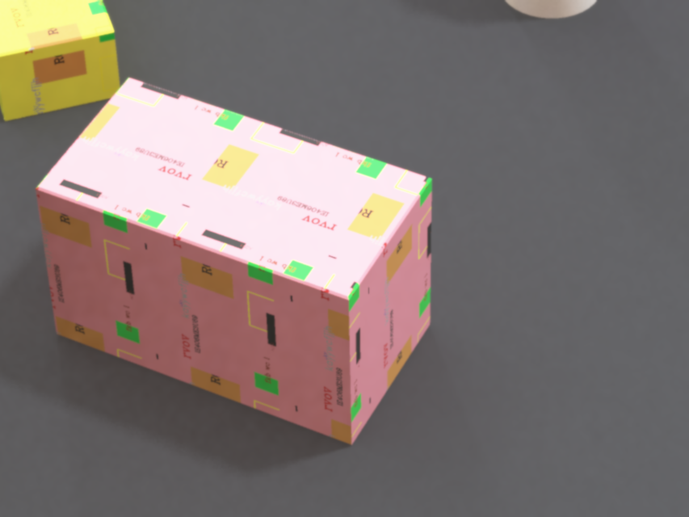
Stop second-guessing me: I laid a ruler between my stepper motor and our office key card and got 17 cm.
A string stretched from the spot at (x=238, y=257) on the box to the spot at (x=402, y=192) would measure 6.5 cm.
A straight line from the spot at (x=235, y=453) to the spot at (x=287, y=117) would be 18 cm long.
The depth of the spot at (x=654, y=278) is 95.8 cm.
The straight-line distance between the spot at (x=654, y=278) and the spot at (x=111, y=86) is 24 cm.
